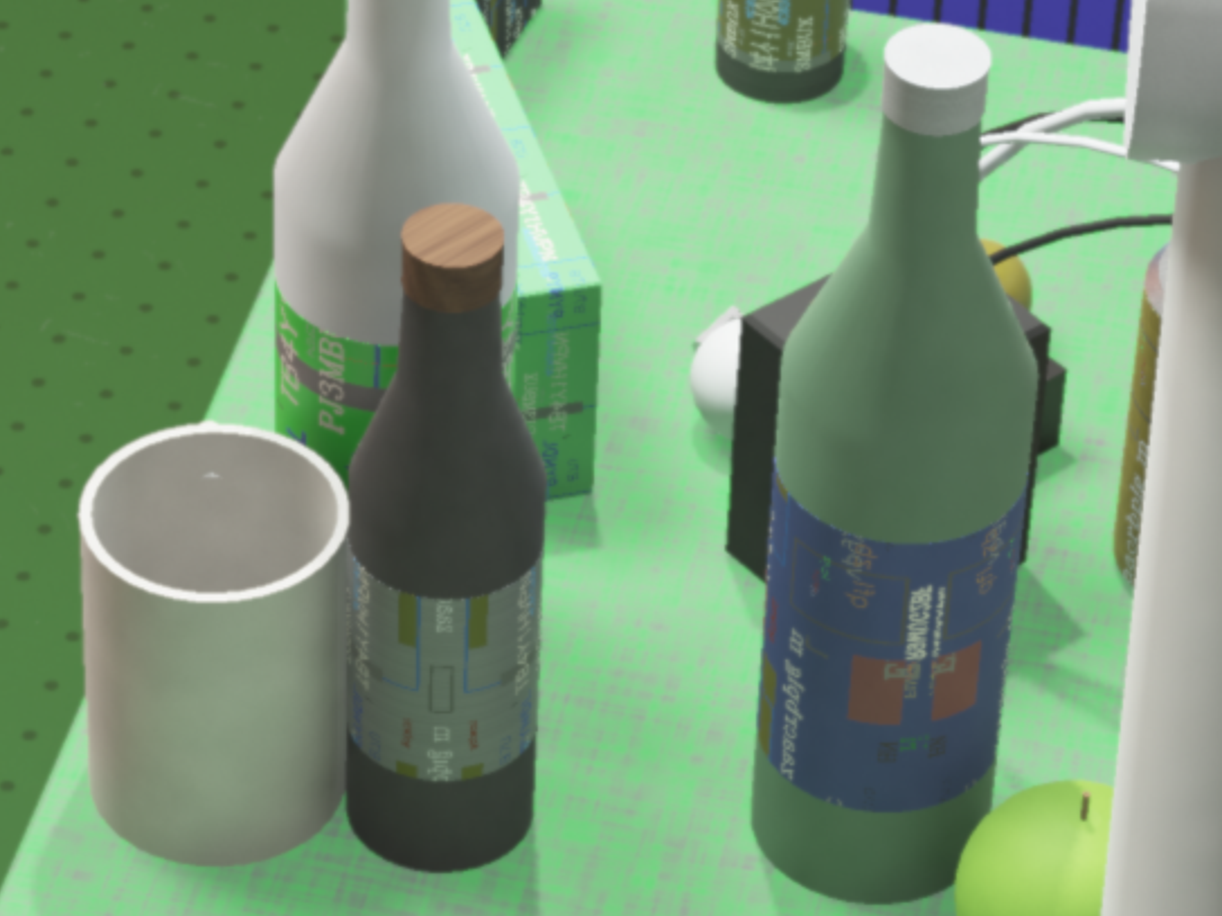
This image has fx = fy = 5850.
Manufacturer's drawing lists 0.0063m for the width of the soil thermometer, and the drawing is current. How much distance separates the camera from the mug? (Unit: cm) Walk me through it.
Physical span ~ 8.0 cm
Opposite edges: (84, 644), (345, 644)
Span in the image = 345 - 84 = 261 px
Distance = focal length * physical span / span in the image = 5850 * 8.0 / 261 = 179.3 cm
